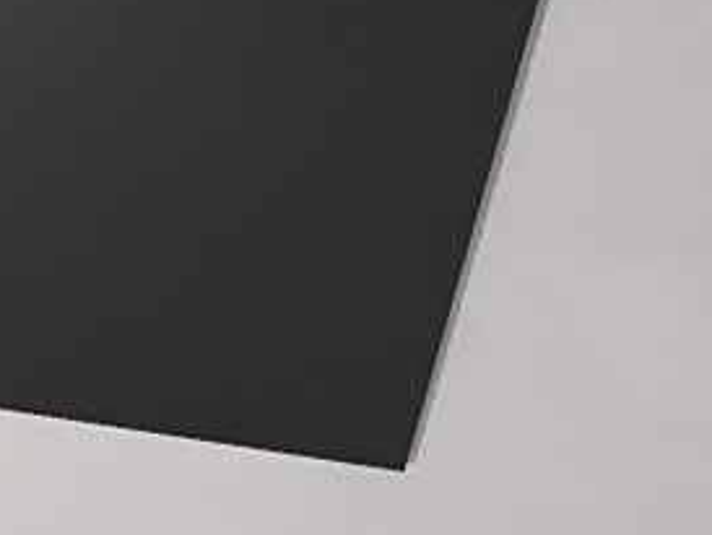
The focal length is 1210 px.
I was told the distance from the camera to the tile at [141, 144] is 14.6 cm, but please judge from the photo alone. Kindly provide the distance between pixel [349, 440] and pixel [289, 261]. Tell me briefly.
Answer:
About 4.4 cm apart.
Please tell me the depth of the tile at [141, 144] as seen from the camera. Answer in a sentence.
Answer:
The tile at [141, 144] sits about 19.3 cm away.
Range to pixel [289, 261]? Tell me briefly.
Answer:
Approximately 20.6 cm.
